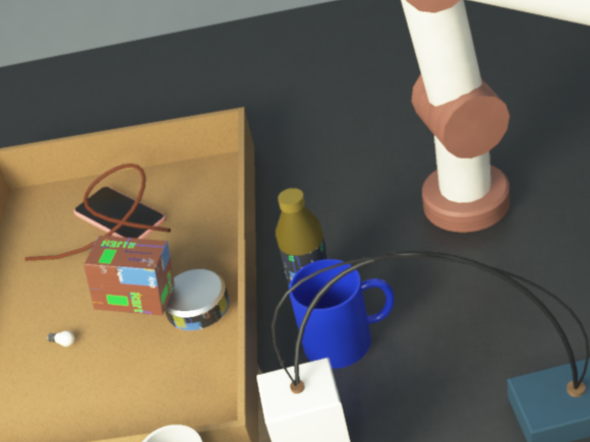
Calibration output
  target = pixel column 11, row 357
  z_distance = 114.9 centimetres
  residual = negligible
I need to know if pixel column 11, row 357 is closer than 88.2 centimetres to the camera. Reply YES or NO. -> NO
